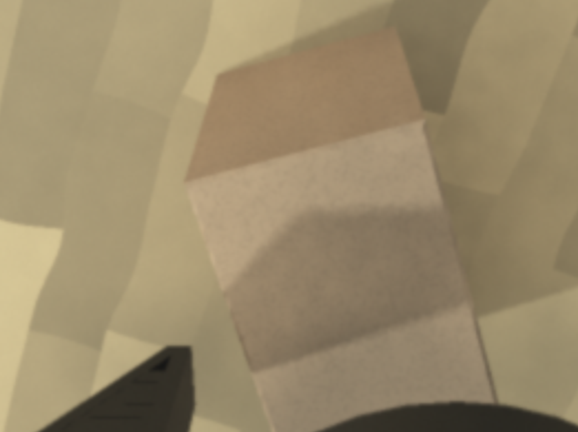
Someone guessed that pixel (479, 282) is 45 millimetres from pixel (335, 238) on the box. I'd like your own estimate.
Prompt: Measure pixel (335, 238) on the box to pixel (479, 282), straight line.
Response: approximately 86 millimetres

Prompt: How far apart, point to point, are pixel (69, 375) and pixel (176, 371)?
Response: approximately 100 millimetres

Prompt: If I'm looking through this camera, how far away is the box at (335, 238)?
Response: approximately 168 millimetres

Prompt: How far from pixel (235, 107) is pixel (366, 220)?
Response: approximately 43 millimetres

